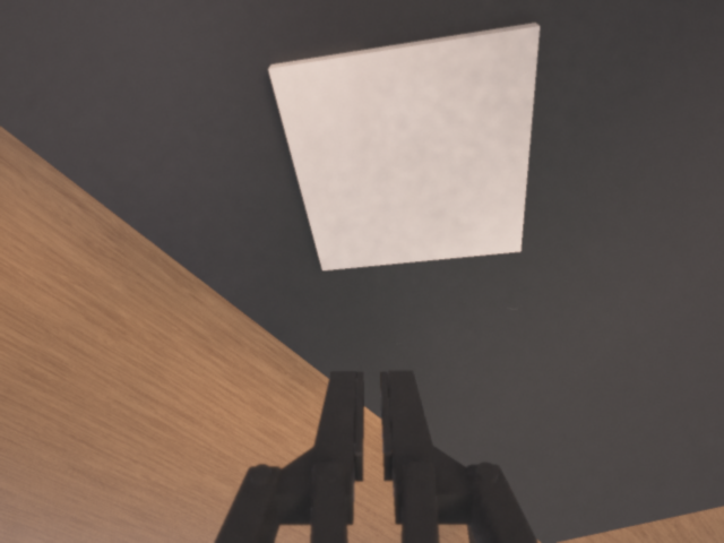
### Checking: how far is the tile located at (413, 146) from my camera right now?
Somewhere near 169 millimetres.

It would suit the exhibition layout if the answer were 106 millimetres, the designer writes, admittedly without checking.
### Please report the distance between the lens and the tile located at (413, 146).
Depth: 169 millimetres.

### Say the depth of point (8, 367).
Close to 1487 millimetres.

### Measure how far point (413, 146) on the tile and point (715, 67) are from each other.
Roughly 105 millimetres in a straight line.

